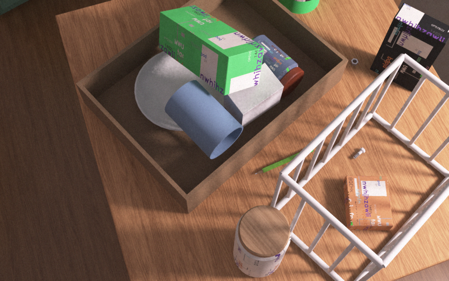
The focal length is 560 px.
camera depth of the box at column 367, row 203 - 38.4 inches.
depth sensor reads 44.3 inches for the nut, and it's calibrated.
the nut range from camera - 44.3 inches.
